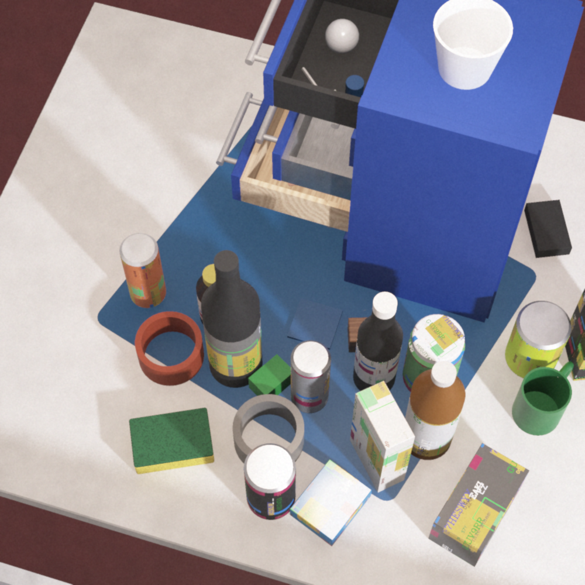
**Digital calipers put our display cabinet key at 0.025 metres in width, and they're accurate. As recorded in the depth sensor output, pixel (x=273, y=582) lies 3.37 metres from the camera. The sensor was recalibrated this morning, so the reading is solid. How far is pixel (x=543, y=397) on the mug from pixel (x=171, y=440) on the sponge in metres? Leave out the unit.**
0.69

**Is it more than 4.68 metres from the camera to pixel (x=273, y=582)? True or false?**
False.

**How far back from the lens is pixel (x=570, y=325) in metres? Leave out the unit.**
2.24

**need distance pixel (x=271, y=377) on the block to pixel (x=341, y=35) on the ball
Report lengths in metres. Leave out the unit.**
0.64

